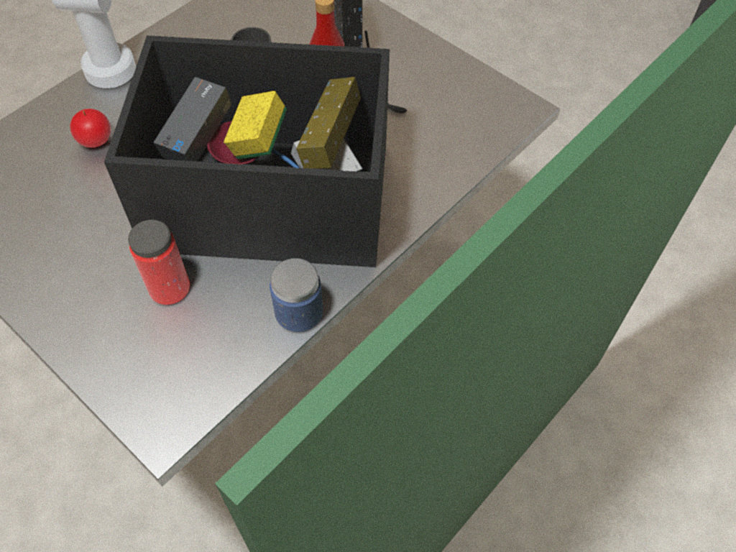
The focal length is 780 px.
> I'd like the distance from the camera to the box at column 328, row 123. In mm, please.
1141 millimetres.
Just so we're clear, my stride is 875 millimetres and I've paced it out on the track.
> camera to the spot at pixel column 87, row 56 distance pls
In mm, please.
1460 millimetres.
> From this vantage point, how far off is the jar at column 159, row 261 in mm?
1111 millimetres.
